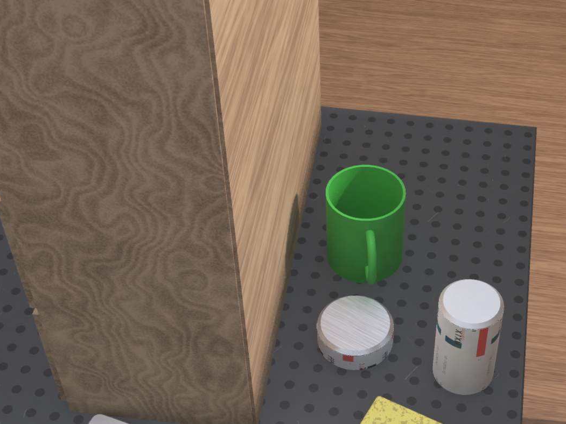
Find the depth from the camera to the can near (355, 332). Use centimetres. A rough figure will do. 116
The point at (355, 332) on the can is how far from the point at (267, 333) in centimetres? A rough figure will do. 10
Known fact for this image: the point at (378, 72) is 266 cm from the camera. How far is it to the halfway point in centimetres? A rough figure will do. 133
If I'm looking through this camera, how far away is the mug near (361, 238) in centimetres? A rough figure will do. 120
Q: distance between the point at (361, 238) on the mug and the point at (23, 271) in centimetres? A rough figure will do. 39
